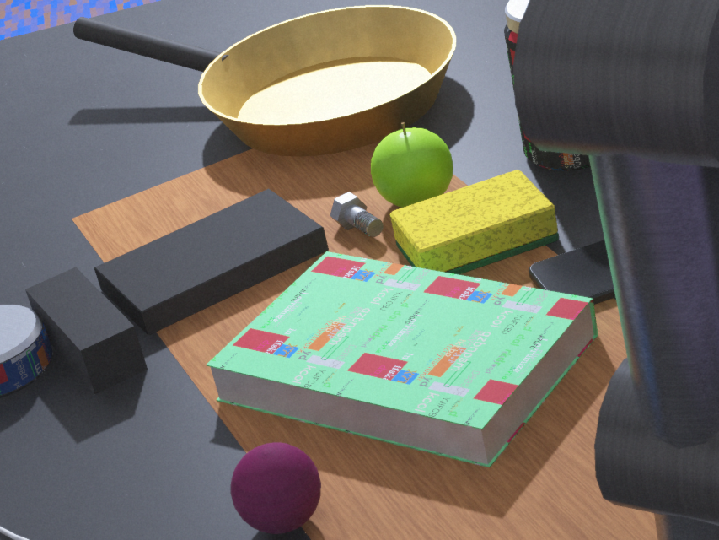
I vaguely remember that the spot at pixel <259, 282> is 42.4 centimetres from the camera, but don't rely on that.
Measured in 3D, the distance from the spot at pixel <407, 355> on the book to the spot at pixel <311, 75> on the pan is 55 centimetres.
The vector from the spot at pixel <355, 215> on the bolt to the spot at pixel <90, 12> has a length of 242.2 centimetres.
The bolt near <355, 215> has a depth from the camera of 138.9 centimetres.
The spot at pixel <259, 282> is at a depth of 136.4 centimetres.
